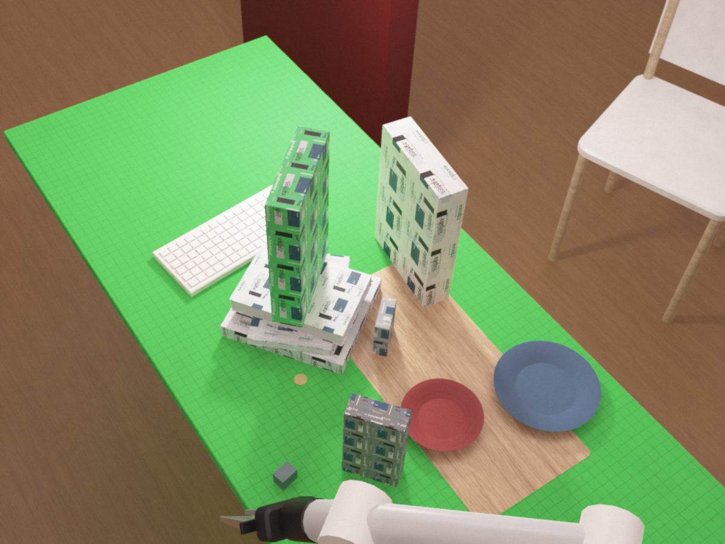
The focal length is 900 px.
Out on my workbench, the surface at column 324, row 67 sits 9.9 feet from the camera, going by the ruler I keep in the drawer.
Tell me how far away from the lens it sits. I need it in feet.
9.9 feet

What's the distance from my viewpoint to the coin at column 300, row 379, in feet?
5.9 feet

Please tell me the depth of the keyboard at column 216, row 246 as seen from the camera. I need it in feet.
6.5 feet

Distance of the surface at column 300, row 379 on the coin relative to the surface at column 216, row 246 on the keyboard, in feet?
1.3 feet

